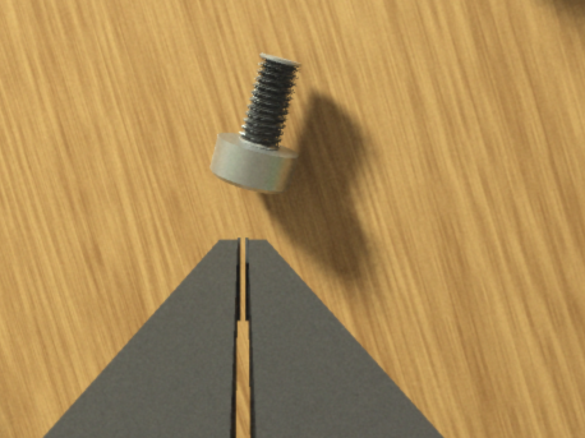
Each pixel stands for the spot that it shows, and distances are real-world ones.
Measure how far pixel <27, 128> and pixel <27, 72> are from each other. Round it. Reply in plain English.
That's roughly 0.03 metres.
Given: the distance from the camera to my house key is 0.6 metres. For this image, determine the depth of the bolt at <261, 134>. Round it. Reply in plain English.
Close to 0.28 metres.
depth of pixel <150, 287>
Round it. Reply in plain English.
0.34 metres or so.
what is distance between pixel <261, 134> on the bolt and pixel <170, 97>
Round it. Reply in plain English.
About 0.07 metres, straight-line.
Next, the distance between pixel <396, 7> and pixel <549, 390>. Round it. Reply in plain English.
Around 0.18 metres.
